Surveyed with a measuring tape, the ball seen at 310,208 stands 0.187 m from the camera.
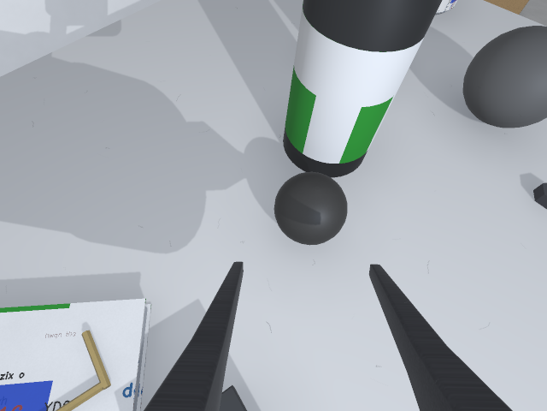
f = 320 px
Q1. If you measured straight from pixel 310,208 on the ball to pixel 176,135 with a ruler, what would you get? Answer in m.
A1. About 0.141 m.

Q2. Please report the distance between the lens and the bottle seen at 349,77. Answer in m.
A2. About 0.176 m.

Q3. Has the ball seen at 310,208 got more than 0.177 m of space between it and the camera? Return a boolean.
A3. True

